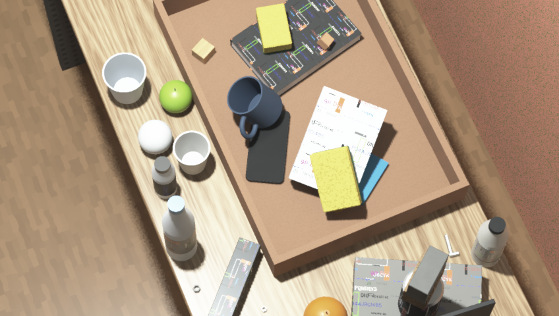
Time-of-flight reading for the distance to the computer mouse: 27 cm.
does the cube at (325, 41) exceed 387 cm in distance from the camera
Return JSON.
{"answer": false}
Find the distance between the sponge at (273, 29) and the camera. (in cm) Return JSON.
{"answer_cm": 320}
